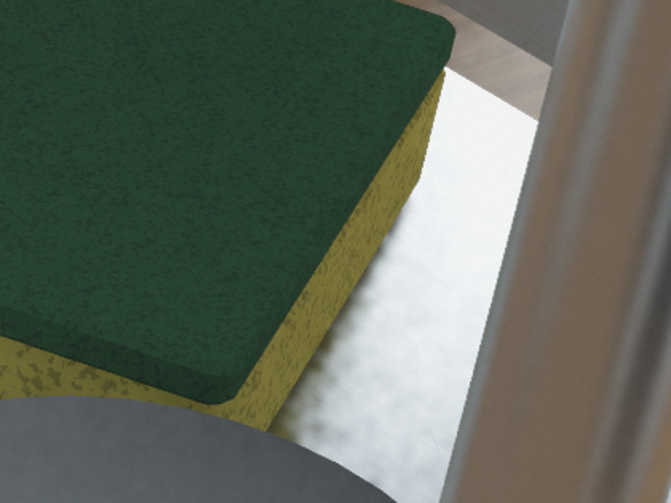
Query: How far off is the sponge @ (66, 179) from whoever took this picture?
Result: About 22.5 inches.
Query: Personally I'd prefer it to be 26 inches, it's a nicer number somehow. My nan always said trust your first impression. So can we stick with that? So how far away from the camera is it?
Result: About 22.5 inches.
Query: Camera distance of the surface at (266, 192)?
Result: About 22.8 inches.
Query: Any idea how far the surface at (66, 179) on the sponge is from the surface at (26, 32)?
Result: About 1.6 inches.
